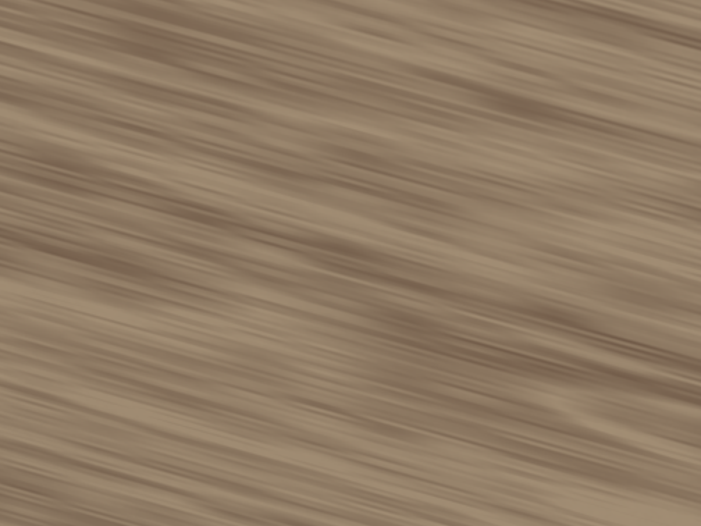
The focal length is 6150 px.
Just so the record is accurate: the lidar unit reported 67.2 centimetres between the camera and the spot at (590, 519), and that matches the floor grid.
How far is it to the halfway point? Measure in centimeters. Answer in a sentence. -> Going by the figure you gave, it's 33.6 centimetres.
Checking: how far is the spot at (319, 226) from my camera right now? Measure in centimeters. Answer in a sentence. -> The camera is 65.4 centimetres from the spot at (319, 226).
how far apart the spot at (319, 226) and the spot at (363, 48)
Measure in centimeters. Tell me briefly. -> 2.6 centimetres
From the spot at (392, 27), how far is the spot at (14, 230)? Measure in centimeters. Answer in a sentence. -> I get 5.7 centimetres.
